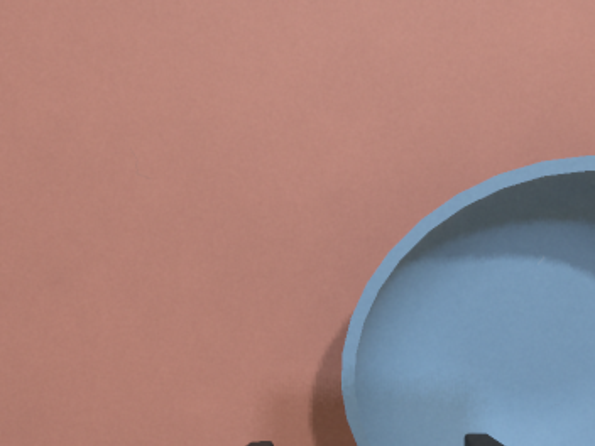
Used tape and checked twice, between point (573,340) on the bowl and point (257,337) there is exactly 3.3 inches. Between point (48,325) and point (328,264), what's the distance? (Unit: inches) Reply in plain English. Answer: 3.1 inches
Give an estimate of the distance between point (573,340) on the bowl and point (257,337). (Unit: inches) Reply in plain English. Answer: 3.3 inches
